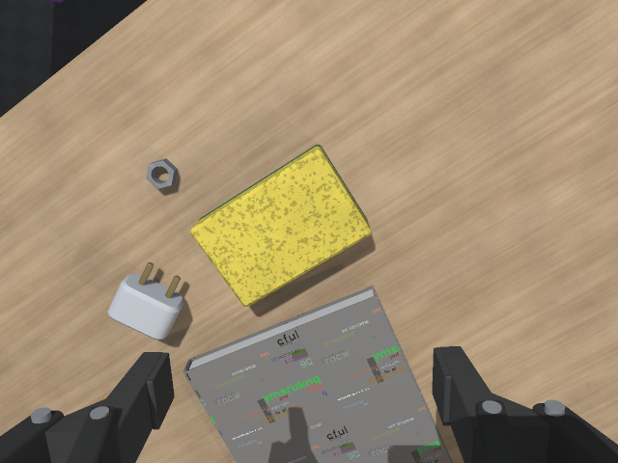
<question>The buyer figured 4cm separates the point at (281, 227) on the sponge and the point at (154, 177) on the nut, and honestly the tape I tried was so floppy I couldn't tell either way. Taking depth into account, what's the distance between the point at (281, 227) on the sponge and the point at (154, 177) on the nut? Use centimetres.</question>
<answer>~8.8cm</answer>
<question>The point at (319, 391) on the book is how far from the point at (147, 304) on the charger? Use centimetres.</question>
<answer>~12.8cm</answer>
